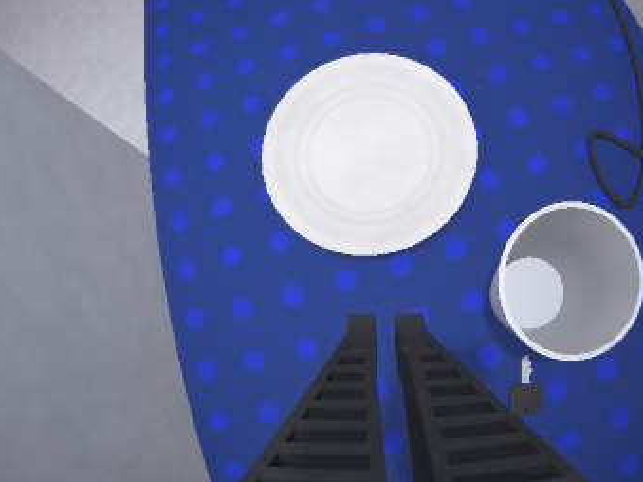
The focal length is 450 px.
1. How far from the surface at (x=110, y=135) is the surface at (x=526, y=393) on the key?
0.903 m
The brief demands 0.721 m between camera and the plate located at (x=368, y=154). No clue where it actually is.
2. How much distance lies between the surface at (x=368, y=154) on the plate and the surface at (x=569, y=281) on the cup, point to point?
0.188 m
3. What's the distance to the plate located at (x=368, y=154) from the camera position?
0.363 m
